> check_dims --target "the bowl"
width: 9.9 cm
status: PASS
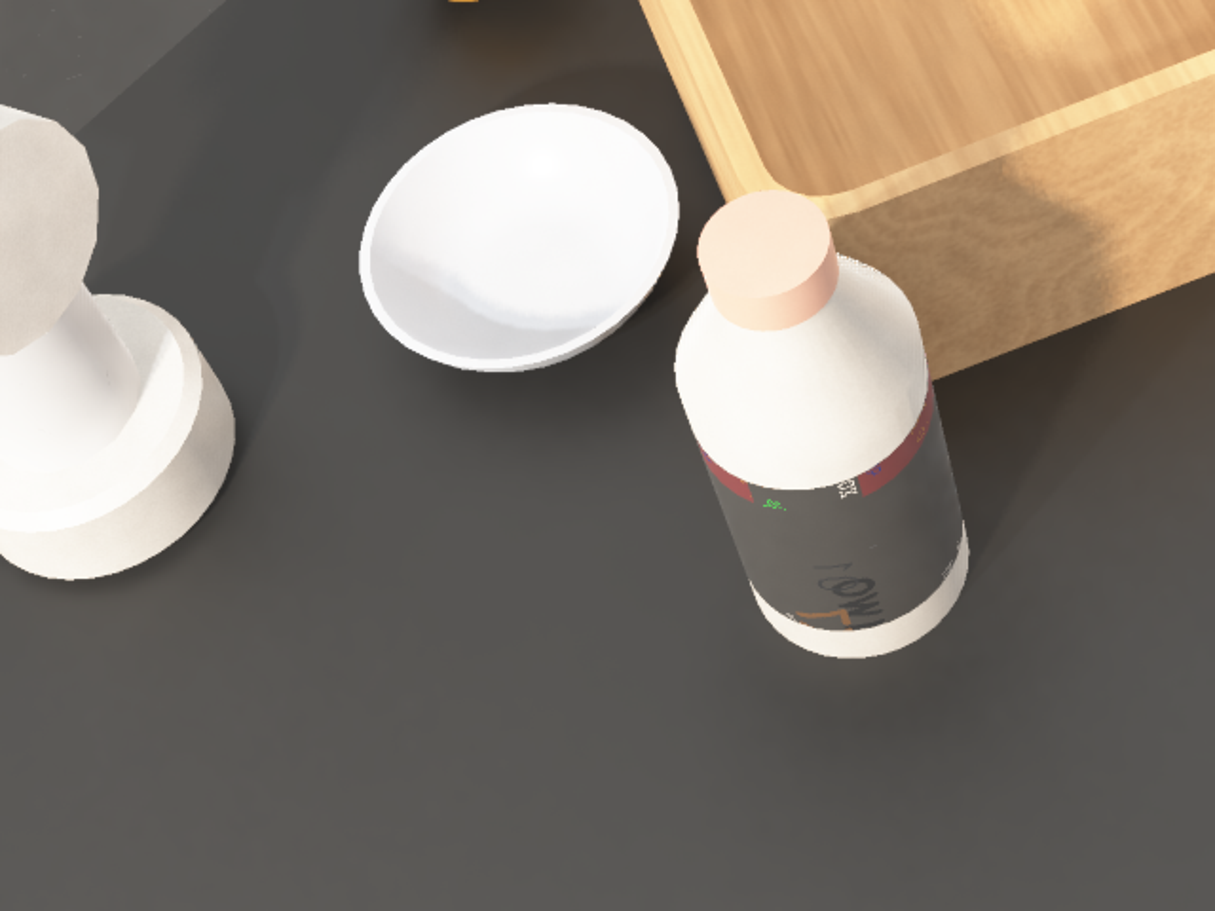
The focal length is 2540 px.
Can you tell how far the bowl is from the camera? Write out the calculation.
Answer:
Physical size = 9.9 cm (as stated)
Edges: (374, 312), (667, 165)
Size in pixels = sqrt((667 - 374)^2 + (312 - 165)^2) = 328 px
Distance from the camera = focal length * physical size / size in pixels = 2540 * 9.9 / 328 = 76.7 cm
